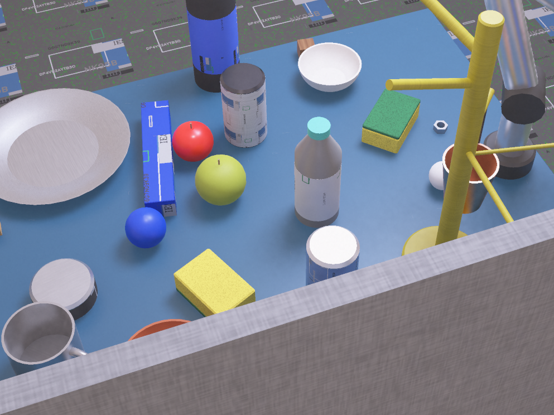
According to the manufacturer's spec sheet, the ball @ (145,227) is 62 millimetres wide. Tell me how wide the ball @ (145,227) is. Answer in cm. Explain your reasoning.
Real span ≈ 6.2 cm (from the question)
No estimate is needed, so the answer is 6.2 cm.
